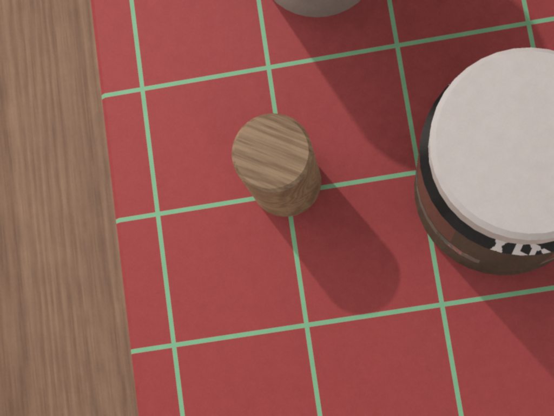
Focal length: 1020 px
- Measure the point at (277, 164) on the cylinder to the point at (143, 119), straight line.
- 9.9 centimetres.
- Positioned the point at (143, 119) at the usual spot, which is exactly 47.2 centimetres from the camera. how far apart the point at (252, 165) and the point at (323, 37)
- 9.9 centimetres.
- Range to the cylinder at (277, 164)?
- 39.9 centimetres.
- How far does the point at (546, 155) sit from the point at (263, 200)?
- 12 centimetres.
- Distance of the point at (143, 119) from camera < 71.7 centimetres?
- Yes.
